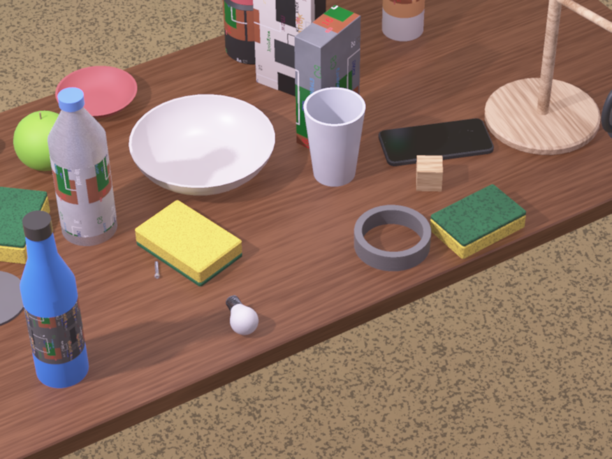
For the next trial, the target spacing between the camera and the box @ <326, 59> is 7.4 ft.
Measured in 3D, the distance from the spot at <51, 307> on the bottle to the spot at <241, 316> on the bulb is 0.8 ft.
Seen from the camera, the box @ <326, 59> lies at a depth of 6.4 ft.
